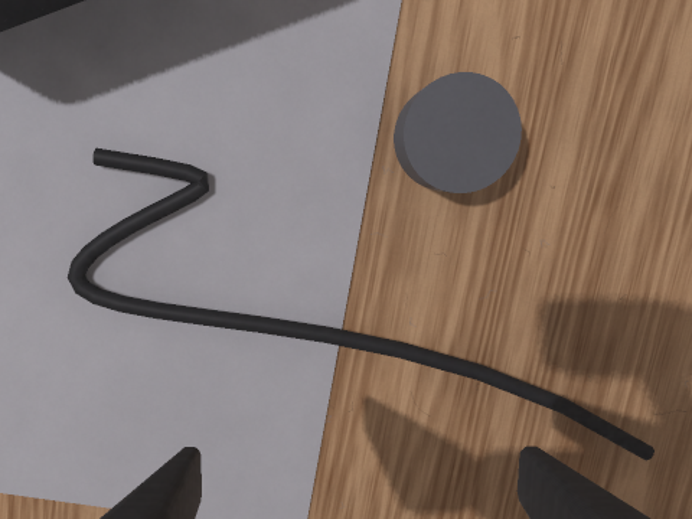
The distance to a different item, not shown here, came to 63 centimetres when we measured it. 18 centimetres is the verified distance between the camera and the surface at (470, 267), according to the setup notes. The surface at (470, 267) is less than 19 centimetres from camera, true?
yes
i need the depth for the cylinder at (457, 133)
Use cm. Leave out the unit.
15
